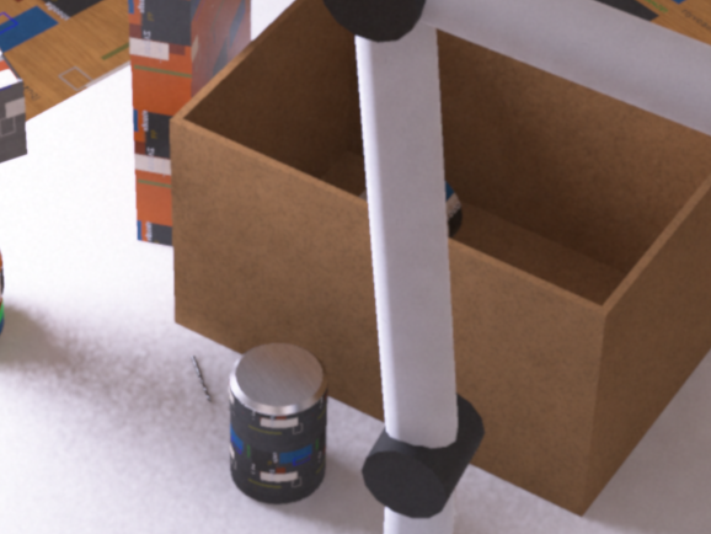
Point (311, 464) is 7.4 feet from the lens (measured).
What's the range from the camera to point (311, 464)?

That's 7.4 feet.

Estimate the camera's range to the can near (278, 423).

The camera is 7.2 feet from the can near (278, 423).

